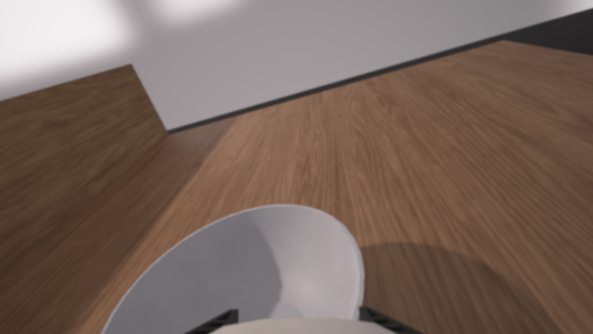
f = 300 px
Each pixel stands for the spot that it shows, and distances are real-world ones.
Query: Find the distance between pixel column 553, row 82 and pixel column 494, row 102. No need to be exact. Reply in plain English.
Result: About 4 inches.
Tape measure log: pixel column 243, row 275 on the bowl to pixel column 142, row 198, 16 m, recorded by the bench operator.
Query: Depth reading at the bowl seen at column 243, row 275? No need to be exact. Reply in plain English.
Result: 12 inches or so.
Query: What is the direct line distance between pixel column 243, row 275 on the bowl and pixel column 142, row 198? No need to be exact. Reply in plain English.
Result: Roughly 16 inches. The 16 m figure must have the wrong number or unit.
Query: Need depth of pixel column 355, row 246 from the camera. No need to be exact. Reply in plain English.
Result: Pixel column 355, row 246 sits about 8 inches away.
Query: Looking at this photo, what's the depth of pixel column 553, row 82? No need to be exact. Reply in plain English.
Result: That's 21 inches.
